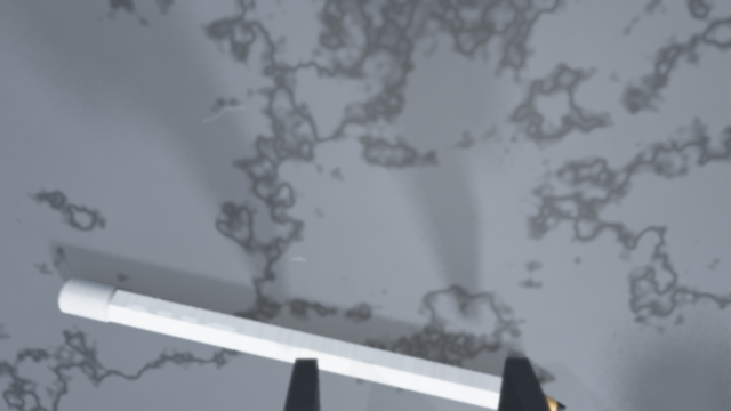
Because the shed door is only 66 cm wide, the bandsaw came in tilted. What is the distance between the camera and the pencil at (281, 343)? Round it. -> roughly 14 cm
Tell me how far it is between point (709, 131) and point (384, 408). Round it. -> roughly 11 cm
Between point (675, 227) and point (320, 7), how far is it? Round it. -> roughly 10 cm
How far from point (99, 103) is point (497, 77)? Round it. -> roughly 10 cm
